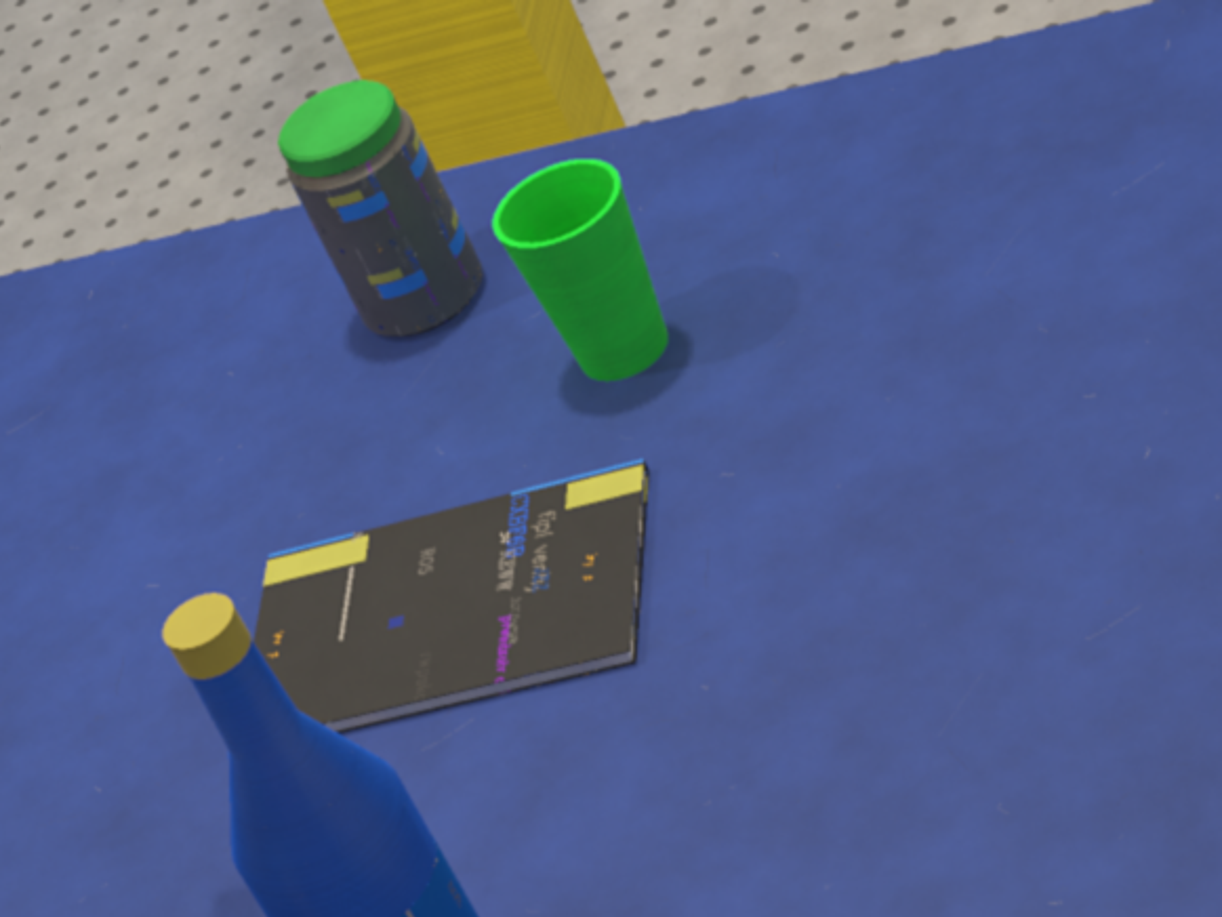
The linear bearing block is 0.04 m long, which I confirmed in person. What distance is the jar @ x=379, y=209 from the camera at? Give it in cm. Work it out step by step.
Real size ≈ 14.4 cm
Edge pixels: (322, 94), (438, 327)
Size in pixels = √((438 − 322)² + (327 − 94)²) = 260 px
Focal length ≈ 3660 px
Distance = focal length × real size ÷ size in pixels = 3660 × 14.4 ÷ 260 = 202.7 cm
